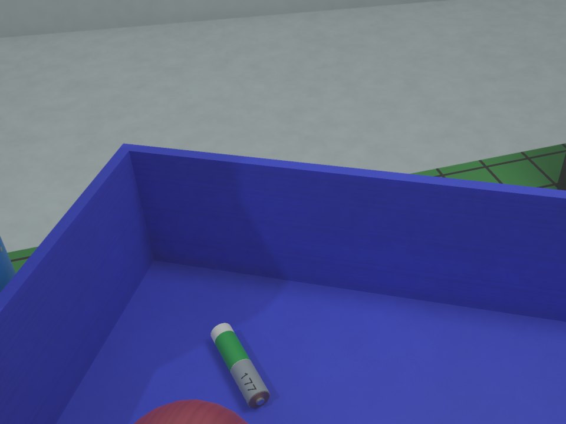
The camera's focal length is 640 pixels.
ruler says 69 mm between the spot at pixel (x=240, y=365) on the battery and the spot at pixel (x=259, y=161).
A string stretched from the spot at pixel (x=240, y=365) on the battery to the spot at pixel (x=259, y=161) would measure 69 mm.
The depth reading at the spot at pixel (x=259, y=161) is 222 mm.
